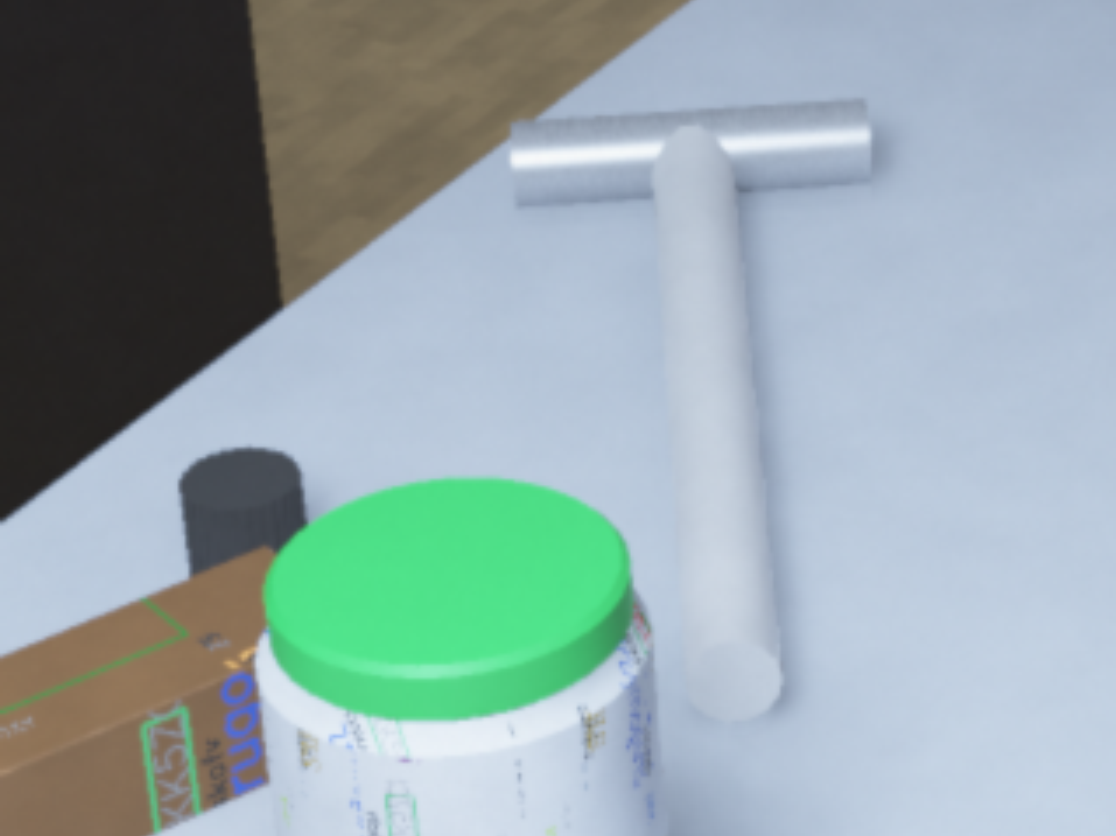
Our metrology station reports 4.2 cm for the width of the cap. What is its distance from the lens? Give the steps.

Real size ≈ 4.2 cm (given)
Edge pixels: (182, 516), (303, 500)
Size in pixels = √((303 − 182)² + (516 − 500)²) = 122 px
Focal length ≈ 4910 px
Depth = focal length × real size / size in pixels = 4910 × 4.2 / 122 = 169.0 cm
